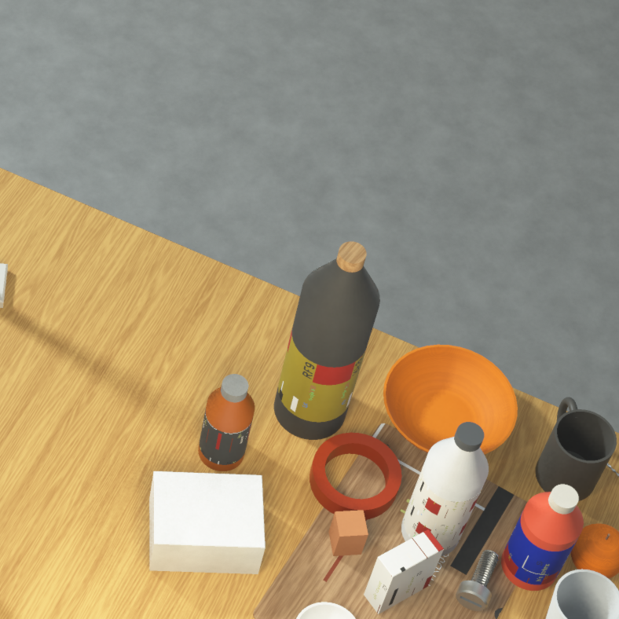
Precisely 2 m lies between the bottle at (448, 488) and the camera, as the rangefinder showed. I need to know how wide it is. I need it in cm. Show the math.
Depth = 200.0 cm (from the question)
Edges: (420, 474), (478, 497)
Span in pixels = √((478 - 420)² + (497 - 474)²) = 62 px
Focal length ≈ 1850 px
Physical span = depth × span in pixels / focal length = 200.0 × 62 / 1850 = 6.7 cm
